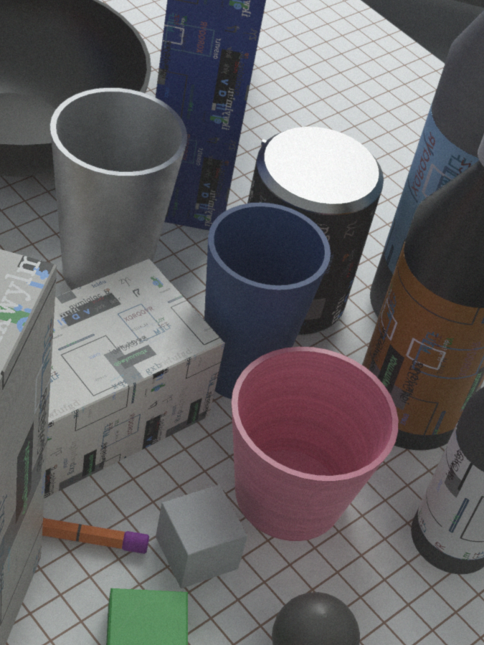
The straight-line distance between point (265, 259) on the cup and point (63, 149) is 12.9cm.
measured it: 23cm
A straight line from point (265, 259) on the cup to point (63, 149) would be 23cm long.
